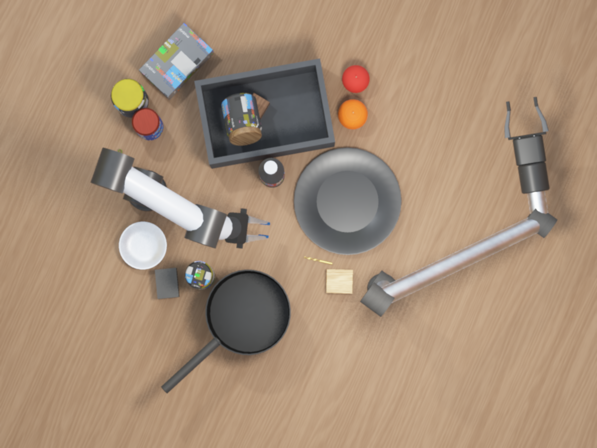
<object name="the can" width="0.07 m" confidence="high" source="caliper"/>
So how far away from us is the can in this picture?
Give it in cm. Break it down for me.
Actual span ≈ 7.0 cm (as stated)
Edge pixels: (136, 132), (158, 115)
Span in pixels = sqrt((158 - 136)^2 + (132 - 115)^2) = 28 px
Focal length ≈ 1880 px
Depth = focal length * actual span / span in pixels = 1880 * 7.0 / 28 = 470.0 cm
